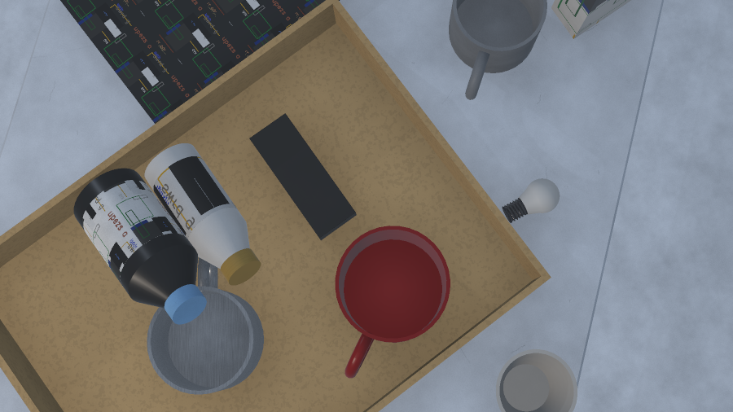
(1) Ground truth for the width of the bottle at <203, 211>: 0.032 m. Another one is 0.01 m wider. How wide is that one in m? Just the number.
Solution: 0.042
